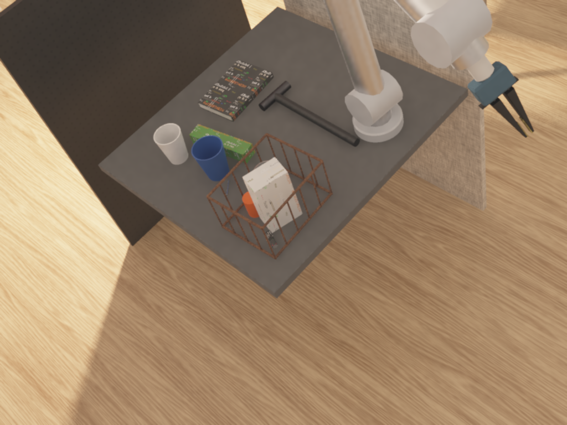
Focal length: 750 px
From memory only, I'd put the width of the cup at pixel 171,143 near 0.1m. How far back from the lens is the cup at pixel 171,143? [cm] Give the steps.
True span ≈ 6.9 cm
Edges: (162, 151), (182, 136)
Span in pixels = √((182 − 162)² + (151 − 136)²) = 25 px
Distance from the camera = focal length × true span ÷ span in pixels = 750 × 6.9 ÷ 25 = 207.0 cm
